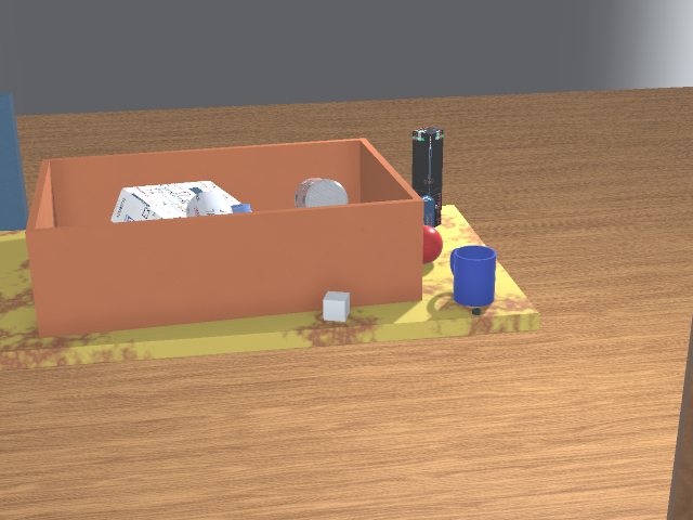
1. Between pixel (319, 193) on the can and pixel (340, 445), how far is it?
~1.09 meters
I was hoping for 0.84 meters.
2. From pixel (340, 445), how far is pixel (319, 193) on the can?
~1.09 meters
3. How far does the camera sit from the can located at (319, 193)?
~1.68 meters
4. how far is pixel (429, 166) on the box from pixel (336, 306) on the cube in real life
~0.45 meters
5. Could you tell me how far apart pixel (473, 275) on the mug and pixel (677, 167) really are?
~3.66 meters
